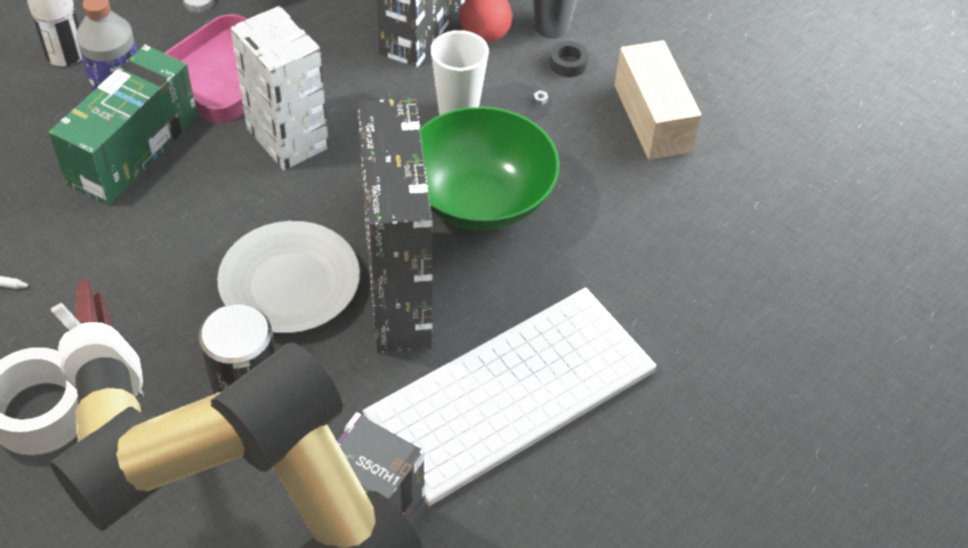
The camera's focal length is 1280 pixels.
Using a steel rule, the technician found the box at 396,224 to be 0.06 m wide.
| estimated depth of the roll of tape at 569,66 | 1.59 m |
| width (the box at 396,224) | 0.06 m |
